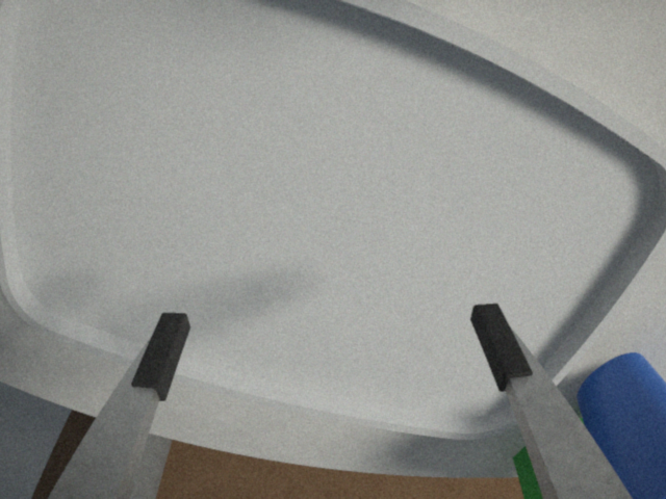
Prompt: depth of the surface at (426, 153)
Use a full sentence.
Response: The surface at (426, 153) sits 6.1 in from the camera.

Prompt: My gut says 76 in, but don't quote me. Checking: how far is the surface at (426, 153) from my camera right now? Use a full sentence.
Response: The surface at (426, 153) sits 6.1 in from the camera.

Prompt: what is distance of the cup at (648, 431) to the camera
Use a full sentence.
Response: The distance from the camera to the cup at (648, 431) is 6.7 in.

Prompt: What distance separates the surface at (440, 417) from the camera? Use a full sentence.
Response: The camera sees the surface at (440, 417) at a depth of 9.5 in.

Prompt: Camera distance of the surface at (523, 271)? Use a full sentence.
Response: The distance from the camera to the surface at (523, 271) is 7.3 in.

